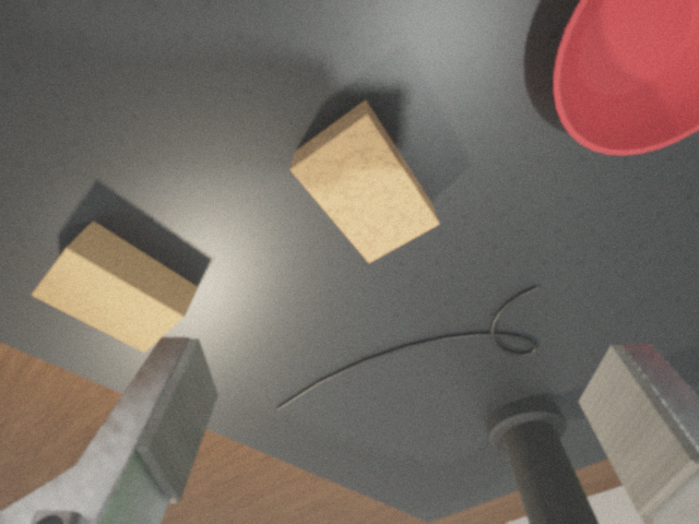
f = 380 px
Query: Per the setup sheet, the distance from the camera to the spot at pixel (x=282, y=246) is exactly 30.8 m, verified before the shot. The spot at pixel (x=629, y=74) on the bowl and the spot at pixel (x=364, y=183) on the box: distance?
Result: 17.3 centimetres
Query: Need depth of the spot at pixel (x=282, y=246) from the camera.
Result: It looks closer to 30.8 centimetres, so I'd double-check that 30.8 m.
